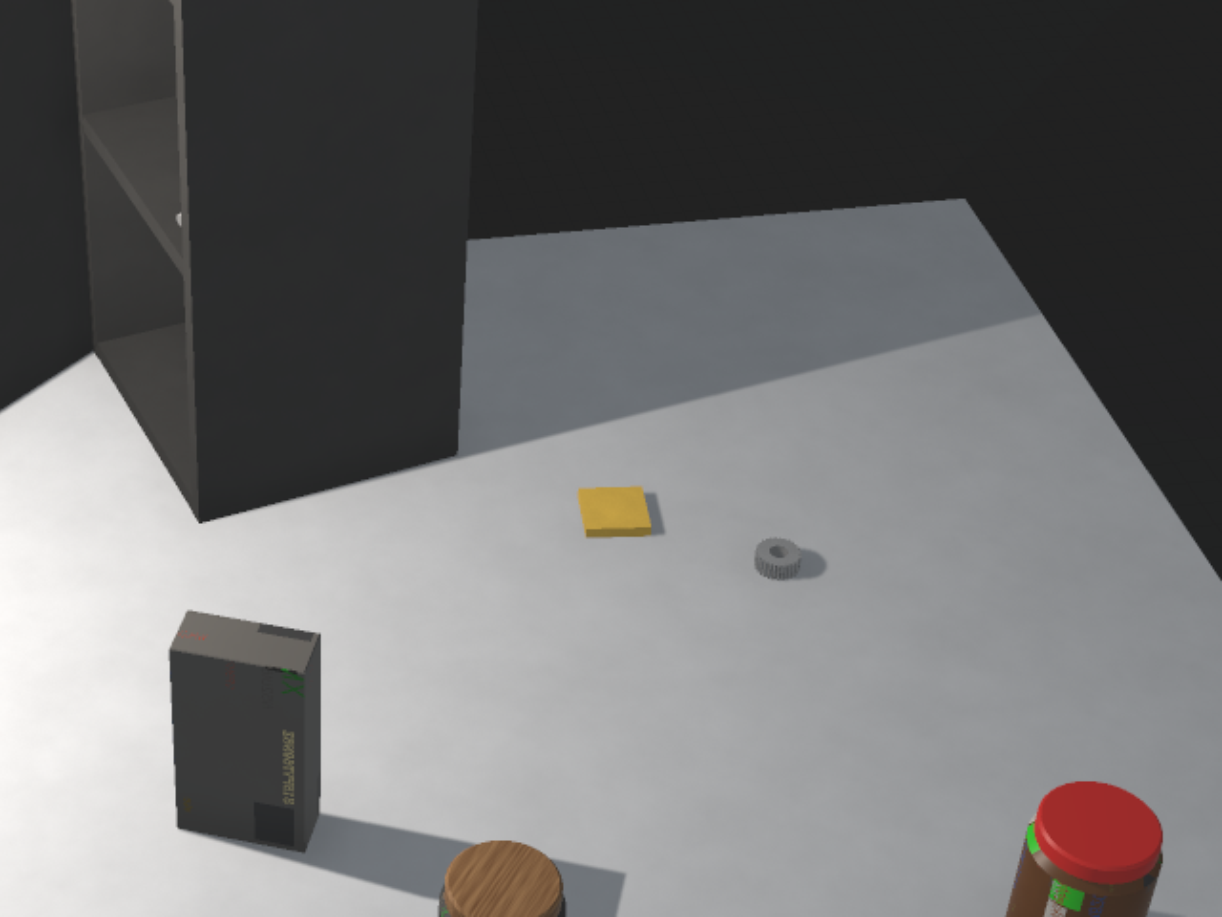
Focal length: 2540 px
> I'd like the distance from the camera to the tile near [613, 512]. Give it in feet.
6.4 feet
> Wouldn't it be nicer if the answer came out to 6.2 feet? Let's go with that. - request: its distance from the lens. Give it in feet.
6.4 feet
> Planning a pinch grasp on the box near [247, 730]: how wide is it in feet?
0.3 feet
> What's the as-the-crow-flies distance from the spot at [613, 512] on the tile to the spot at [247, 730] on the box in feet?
1.4 feet
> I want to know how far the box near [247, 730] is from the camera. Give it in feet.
5.3 feet
